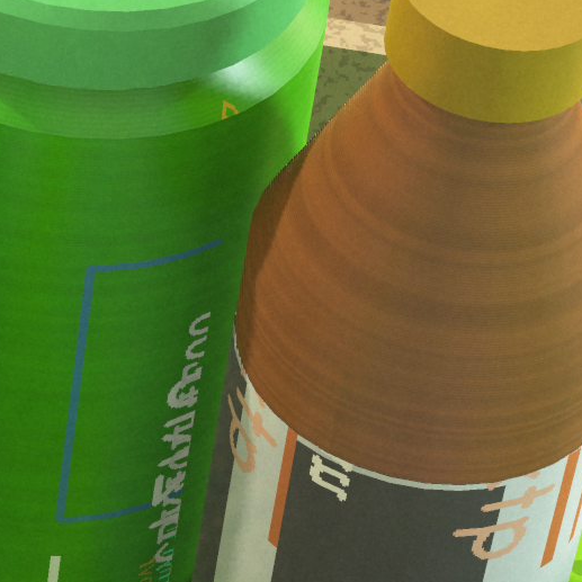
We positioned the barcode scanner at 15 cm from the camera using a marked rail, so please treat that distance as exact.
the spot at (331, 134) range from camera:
56 cm.
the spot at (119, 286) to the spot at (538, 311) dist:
7 cm.
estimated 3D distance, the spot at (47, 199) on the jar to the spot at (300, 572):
7 cm.
